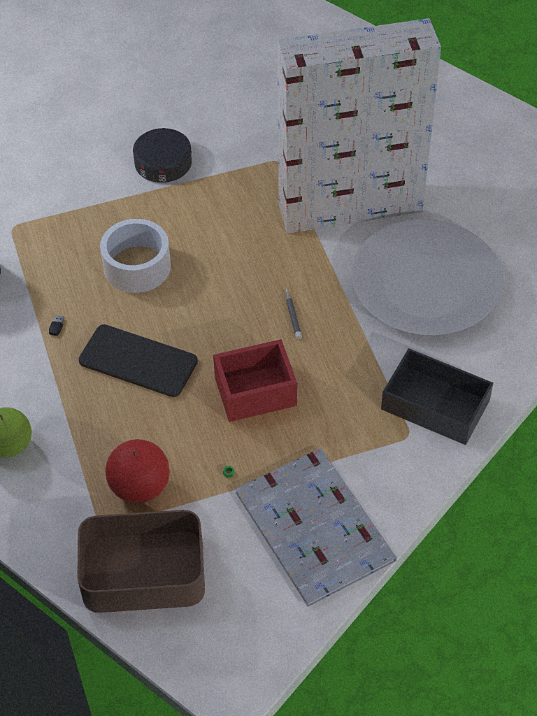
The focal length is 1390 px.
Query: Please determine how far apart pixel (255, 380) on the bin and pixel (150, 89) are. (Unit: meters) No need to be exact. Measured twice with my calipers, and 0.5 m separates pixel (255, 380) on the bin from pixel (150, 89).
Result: 0.5 m
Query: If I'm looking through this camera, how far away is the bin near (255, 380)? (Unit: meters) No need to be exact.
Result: 1.6 m
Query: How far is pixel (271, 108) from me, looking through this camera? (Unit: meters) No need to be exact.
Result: 1.8 m
